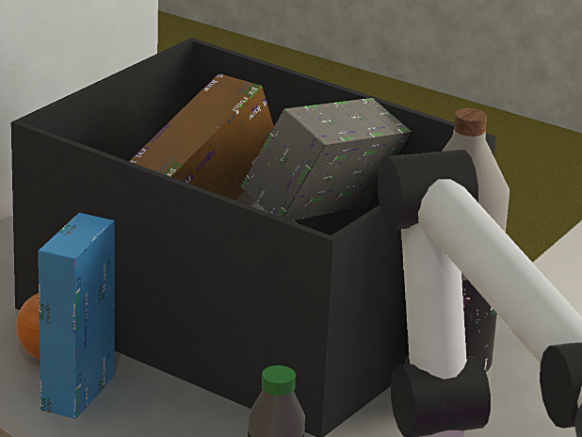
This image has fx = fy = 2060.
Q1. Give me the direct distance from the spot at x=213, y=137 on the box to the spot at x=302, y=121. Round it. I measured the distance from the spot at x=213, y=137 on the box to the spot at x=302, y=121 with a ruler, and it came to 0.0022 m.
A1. That 0.0022 m doesn't fit this picture. I'd estimate 0.1 m.

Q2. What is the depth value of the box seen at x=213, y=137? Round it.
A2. 2.1 m.

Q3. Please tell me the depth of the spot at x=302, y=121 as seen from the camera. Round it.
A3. 2.1 m.

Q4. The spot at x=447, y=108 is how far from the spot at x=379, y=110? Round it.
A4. 2.8 m.

